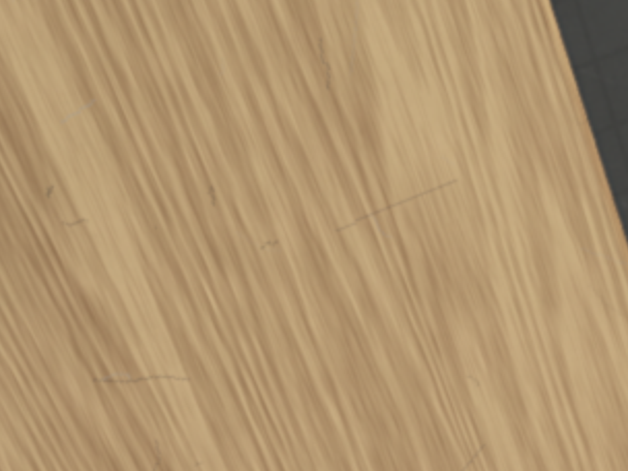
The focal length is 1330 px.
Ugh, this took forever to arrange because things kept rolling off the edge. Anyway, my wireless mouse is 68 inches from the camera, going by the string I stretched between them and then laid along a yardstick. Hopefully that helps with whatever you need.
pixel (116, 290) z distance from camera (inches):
9.5
